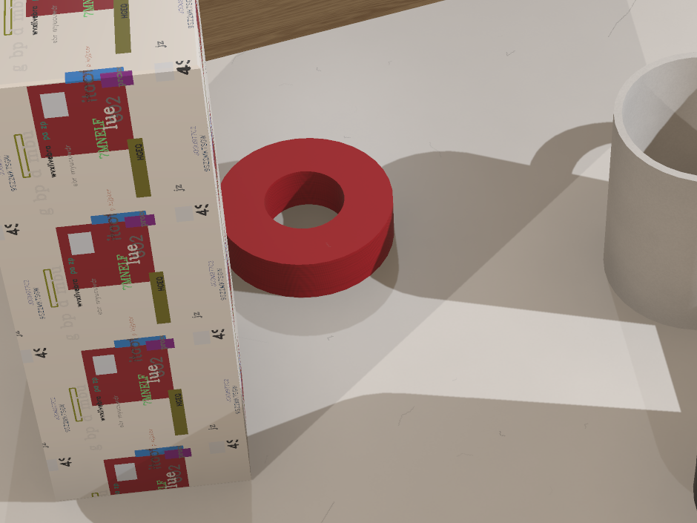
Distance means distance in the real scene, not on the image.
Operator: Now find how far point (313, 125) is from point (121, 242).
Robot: approximately 9.3 in
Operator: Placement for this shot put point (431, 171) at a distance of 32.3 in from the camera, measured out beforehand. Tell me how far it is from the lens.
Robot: 32.3 in
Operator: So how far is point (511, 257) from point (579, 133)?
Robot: approximately 2.9 in
